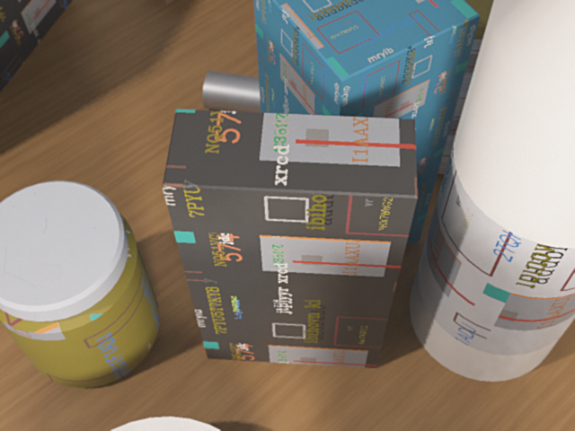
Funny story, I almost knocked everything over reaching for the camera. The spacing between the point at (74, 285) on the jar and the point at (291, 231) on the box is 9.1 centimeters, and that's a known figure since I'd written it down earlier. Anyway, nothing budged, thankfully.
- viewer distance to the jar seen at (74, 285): 29.1 centimeters
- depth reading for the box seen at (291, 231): 25.8 centimeters
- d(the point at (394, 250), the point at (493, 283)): 4.5 centimeters
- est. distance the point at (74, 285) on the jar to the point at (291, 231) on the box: 9.1 centimeters
